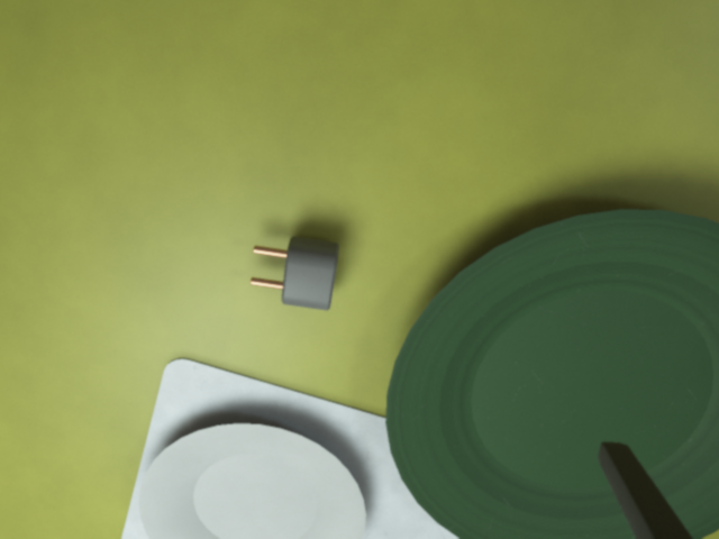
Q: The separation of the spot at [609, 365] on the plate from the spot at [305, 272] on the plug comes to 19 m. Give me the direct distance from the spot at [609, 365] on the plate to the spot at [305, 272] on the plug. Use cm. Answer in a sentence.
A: I think there's been a mix-up: it looks like 19 cm, not 19 m.
